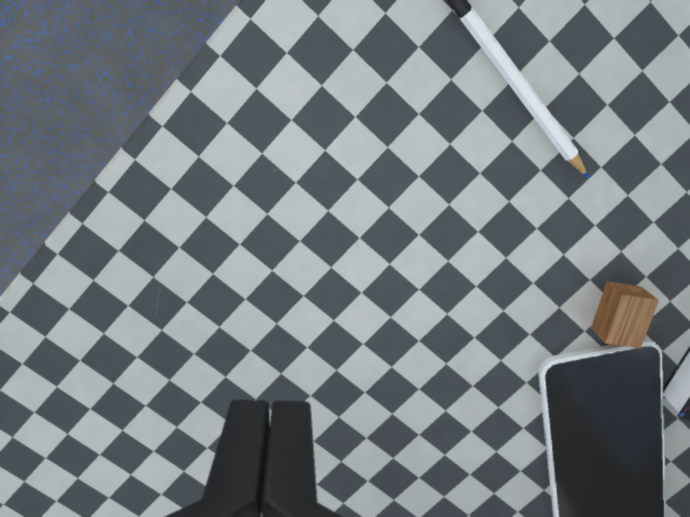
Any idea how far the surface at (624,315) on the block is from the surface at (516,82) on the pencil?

0.152 m

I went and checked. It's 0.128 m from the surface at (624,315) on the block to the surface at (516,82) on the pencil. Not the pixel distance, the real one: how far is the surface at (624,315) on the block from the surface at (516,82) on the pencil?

0.128 m

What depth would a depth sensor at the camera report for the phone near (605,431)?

0.355 m

